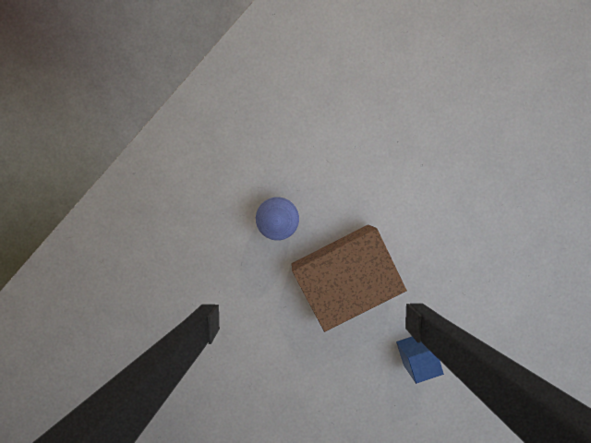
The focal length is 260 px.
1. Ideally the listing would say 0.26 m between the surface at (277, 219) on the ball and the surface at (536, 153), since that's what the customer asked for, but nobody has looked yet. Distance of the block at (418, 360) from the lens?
Close to 0.327 m.
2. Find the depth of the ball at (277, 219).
It's roughly 0.289 m from the lens.
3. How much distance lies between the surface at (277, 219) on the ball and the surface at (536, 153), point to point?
About 0.347 m apart.
